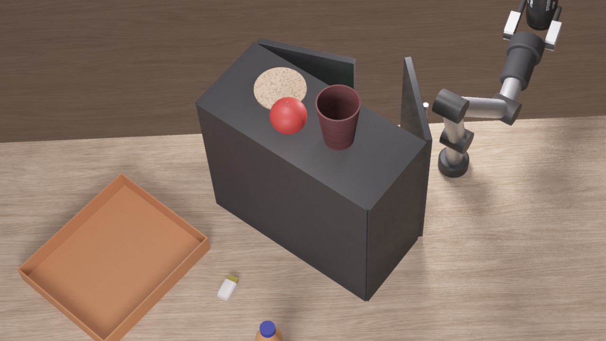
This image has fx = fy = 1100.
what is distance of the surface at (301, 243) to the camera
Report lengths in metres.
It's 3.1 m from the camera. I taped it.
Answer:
3.1
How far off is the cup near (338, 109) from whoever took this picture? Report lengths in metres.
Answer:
2.8
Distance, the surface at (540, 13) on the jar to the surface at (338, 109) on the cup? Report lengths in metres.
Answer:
0.9
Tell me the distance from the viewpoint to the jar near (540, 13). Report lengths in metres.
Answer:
3.3
